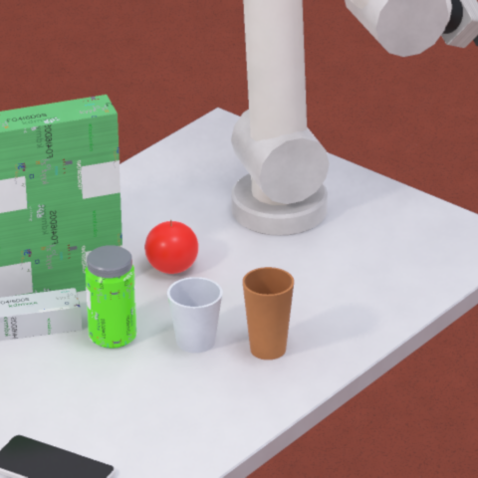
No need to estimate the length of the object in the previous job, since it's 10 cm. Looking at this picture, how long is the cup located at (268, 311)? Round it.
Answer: Approx. 12 cm
